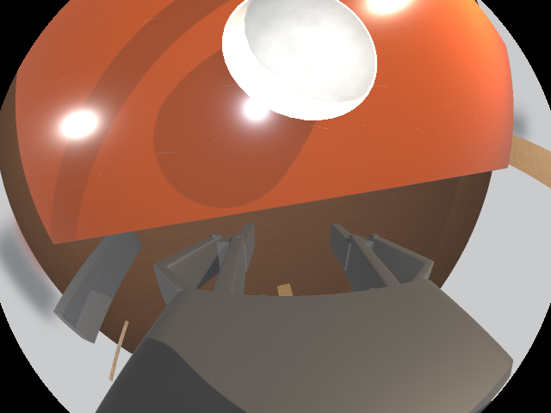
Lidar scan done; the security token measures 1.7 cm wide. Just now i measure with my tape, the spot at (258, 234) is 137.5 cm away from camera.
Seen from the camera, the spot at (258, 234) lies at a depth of 137.5 cm.
